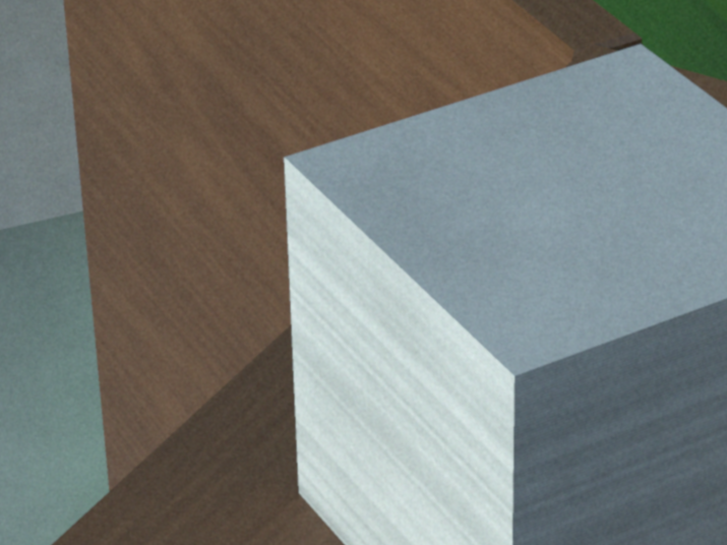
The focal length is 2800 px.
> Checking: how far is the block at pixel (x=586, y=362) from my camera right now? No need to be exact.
Estimated at 0.31 m.
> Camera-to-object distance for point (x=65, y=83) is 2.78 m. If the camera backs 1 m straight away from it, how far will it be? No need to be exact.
Going by the figure you gave, it's 3.78 m.
